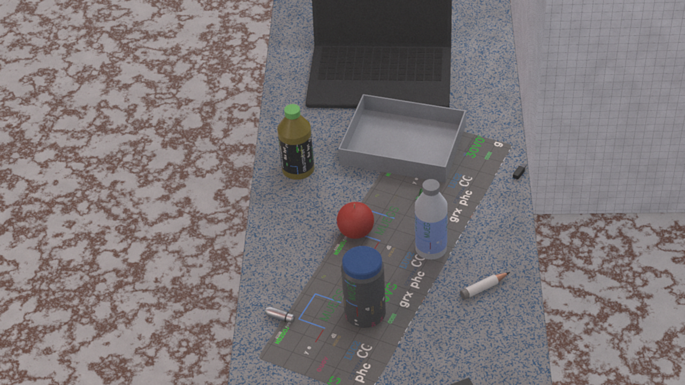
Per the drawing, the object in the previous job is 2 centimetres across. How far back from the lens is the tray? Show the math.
Real size ≈ 23.3 cm
Opposite edges: (348, 128), (457, 147)
Size in pixels = sqrt((457 - 348)^2 + (147 - 128)^2) = 111 px
Focal length ≈ 1250 px
Distance = focal length * real size / size in pixels = 1250 * 23.3 / 111 = 262.4 cm
